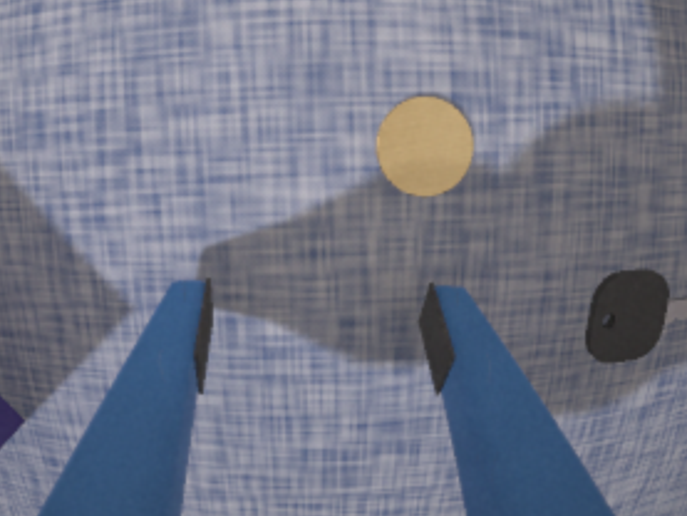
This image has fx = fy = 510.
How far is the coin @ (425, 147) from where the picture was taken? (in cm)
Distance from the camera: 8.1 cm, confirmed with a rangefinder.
8.1 cm from the camera.
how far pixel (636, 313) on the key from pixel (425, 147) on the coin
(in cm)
5.5 cm
